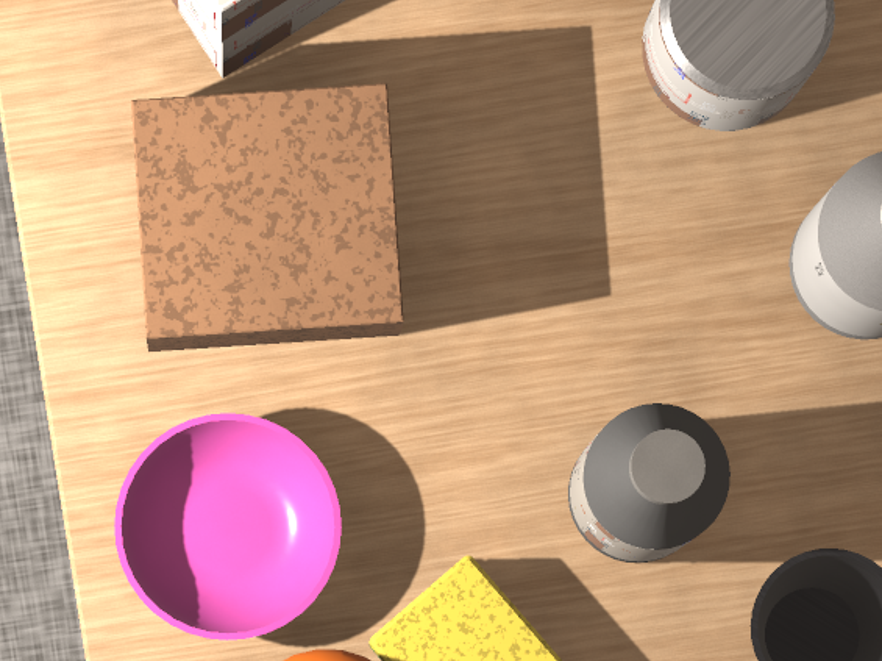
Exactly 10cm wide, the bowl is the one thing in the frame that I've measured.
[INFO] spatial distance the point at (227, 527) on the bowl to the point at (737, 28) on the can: 32cm
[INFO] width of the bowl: 10cm
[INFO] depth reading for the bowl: 251cm
